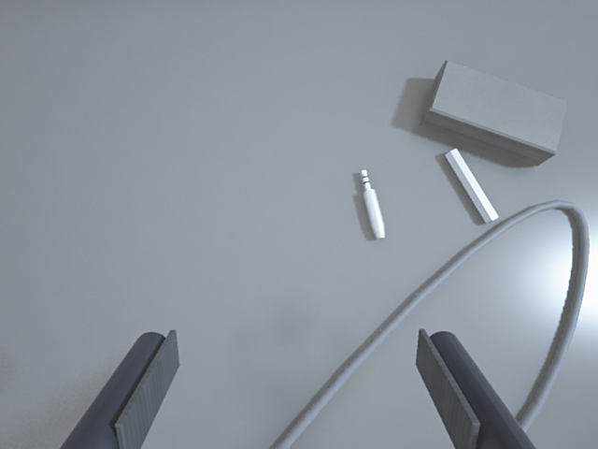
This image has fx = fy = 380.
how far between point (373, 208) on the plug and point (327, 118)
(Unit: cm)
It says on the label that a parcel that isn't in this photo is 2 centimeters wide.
6.7 centimeters.

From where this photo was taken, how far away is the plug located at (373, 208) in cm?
21.9 centimeters.

